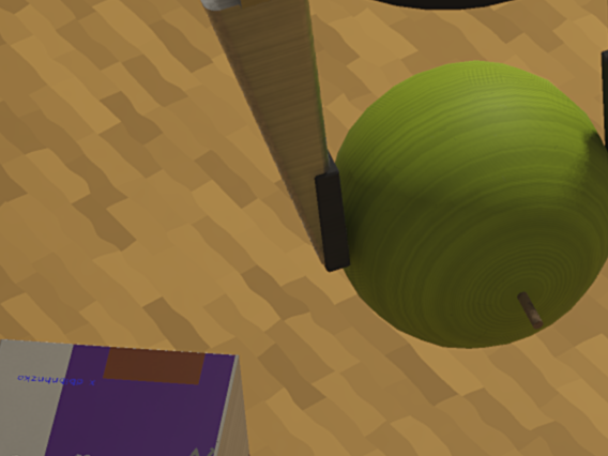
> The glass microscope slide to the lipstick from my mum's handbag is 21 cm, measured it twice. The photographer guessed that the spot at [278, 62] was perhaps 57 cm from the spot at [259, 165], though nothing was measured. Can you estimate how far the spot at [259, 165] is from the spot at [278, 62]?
58 cm.
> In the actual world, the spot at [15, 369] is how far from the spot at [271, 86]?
27 cm.
